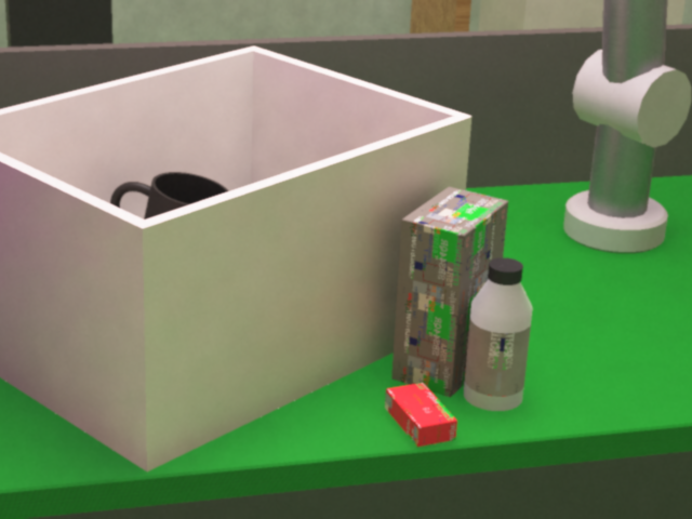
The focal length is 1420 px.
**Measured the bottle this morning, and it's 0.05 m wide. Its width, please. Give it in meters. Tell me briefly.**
Based on your figure, 0.05 m.

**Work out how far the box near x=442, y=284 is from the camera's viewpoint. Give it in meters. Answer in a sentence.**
That's 1.21 m.

